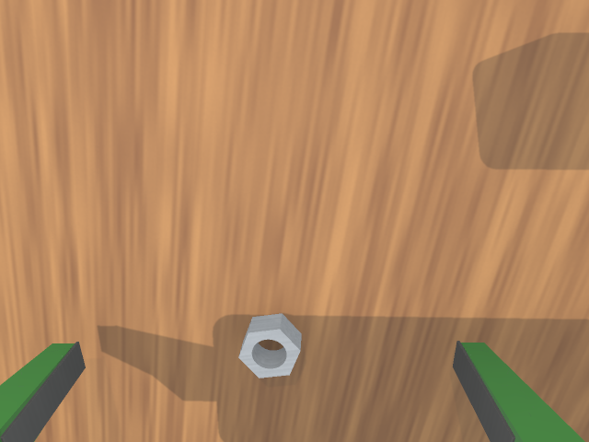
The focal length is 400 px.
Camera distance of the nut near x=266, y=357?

About 12.2 cm.

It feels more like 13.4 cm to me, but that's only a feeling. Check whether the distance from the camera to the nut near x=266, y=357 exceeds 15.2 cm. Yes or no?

No.

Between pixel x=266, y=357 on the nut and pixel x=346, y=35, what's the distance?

Somewhere around 9.3 cm.

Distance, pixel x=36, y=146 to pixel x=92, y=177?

I get 1.6 cm.

